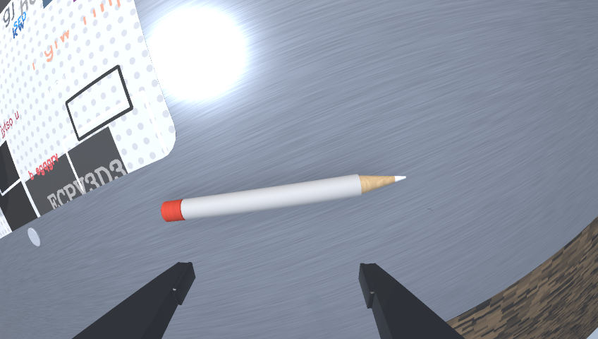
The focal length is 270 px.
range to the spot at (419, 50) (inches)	5.3
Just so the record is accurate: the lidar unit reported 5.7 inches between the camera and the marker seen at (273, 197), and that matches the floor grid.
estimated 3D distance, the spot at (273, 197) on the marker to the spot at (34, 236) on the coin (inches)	9.4
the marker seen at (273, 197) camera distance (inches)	5.7
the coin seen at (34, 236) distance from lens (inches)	6.4
